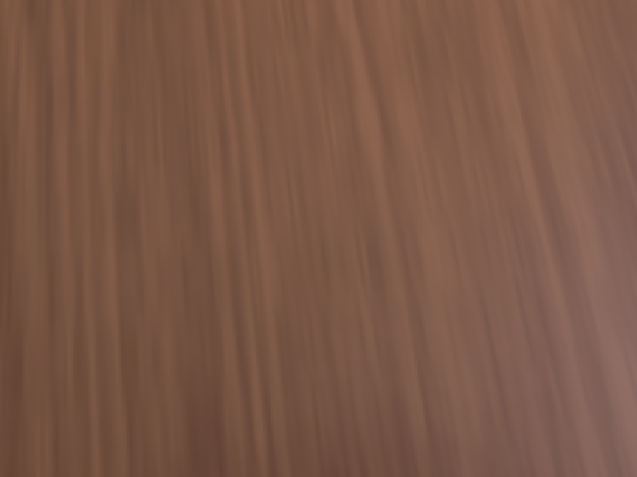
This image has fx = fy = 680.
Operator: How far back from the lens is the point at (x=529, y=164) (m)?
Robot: 0.17
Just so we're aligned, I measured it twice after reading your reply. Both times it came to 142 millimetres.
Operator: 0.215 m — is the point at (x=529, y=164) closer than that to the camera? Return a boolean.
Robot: true
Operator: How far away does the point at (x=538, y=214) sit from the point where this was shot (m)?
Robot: 0.139
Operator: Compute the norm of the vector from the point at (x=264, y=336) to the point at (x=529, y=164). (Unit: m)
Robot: 0.064
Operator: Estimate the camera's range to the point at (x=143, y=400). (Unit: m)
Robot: 0.126
